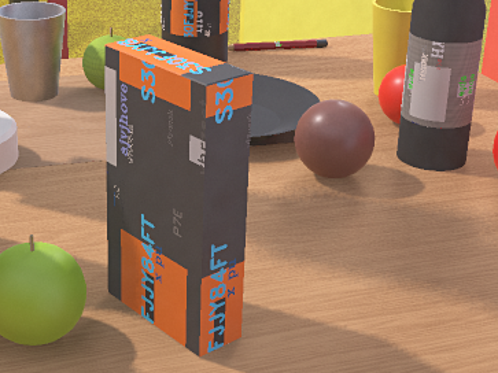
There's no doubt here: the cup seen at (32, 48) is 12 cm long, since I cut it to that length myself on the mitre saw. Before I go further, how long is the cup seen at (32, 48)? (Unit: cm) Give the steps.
Real span ≈ 12.0 cm (from the question)
No estimate is needed, so the answer is 12.0 cm.
